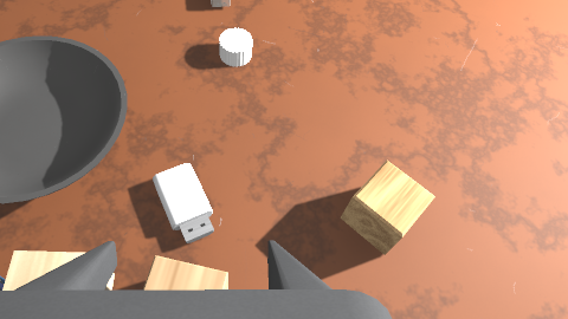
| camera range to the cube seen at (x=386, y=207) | 199 millimeters |
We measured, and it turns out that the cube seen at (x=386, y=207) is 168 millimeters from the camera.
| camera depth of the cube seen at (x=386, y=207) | 168 millimeters |
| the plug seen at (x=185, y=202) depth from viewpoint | 177 millimeters |
